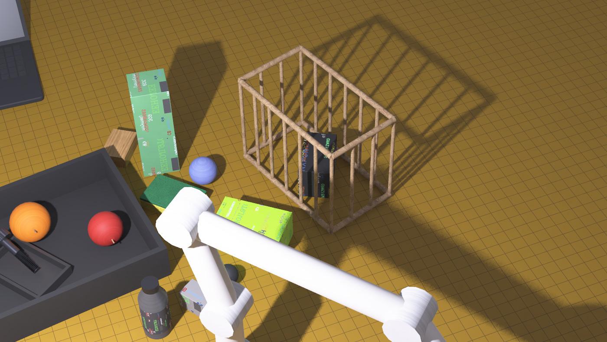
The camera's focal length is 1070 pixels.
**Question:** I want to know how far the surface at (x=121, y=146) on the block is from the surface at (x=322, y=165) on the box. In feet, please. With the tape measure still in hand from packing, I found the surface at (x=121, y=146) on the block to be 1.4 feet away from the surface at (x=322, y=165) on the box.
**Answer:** 1.4

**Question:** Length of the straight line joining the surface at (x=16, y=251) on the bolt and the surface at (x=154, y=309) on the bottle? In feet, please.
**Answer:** 1.1

